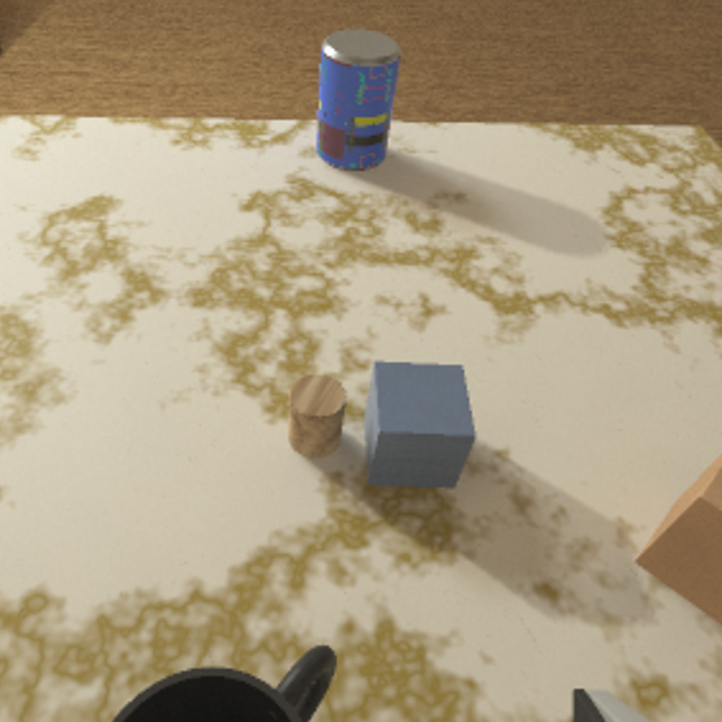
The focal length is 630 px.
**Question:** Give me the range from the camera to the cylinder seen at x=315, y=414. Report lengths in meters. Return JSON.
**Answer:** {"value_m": 0.382}

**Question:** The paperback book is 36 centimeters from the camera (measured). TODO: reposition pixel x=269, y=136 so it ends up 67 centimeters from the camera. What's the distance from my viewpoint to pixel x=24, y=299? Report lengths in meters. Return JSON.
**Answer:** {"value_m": 0.486}

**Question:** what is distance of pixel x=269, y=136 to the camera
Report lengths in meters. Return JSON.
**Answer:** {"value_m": 0.697}

